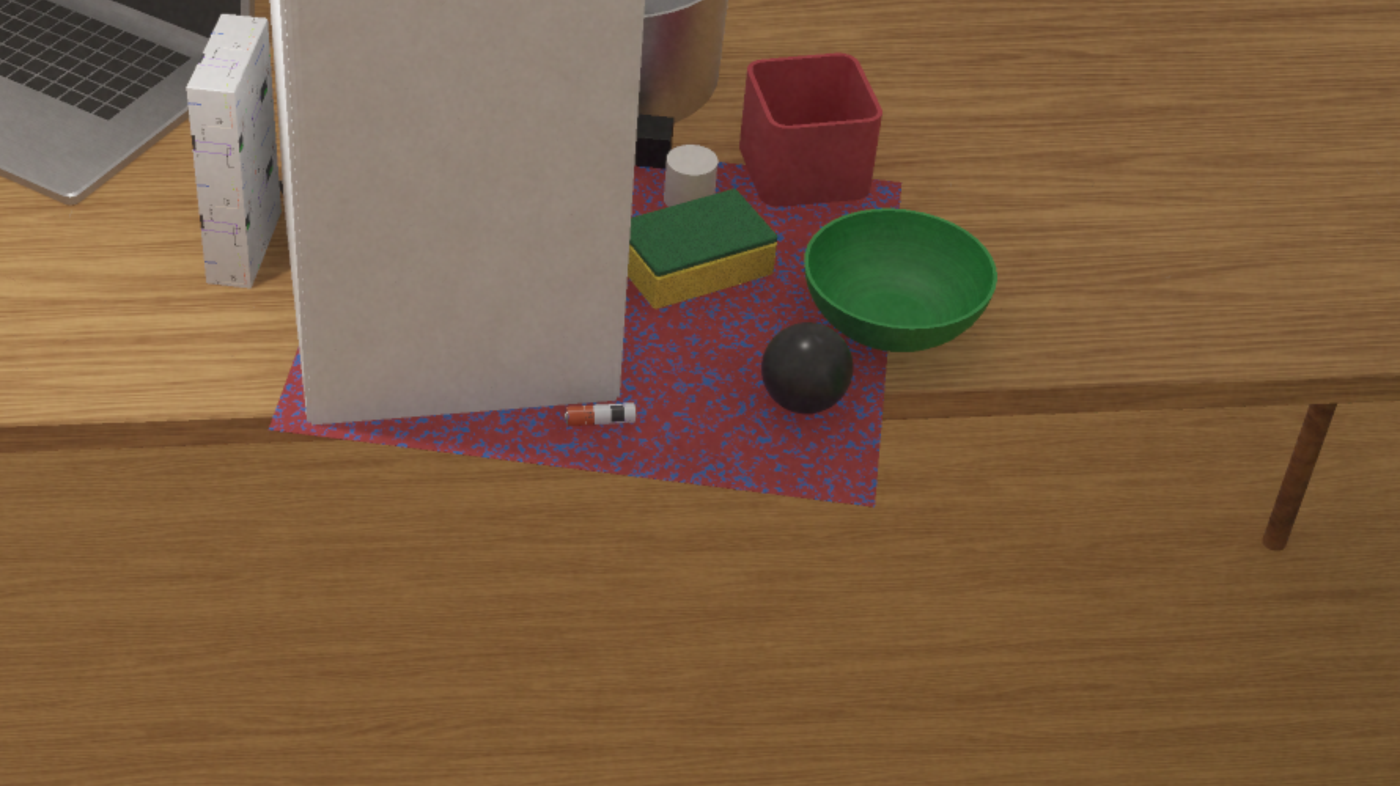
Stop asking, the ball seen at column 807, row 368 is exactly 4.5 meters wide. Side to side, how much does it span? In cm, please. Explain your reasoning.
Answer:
4.5 meters can't be right, so I'll go by the picture.
Depth ~ 164.6 cm
Endpoints: (775, 400), (839, 335)
Size in pixels = sqrt((839 - 775)**2 + (400 - 335)**2) = 91 px
Focal length ~ 2290 px
Real size = depth * size in pixels / focal length = 164.6 * 91 / 2290 = 6.5 cm
